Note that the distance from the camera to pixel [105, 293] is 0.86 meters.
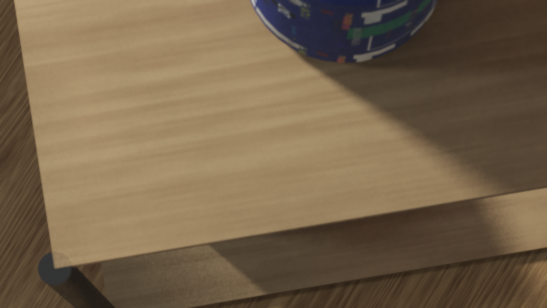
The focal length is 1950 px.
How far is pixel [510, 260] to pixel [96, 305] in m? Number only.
0.213
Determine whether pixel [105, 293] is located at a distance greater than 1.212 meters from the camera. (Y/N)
N
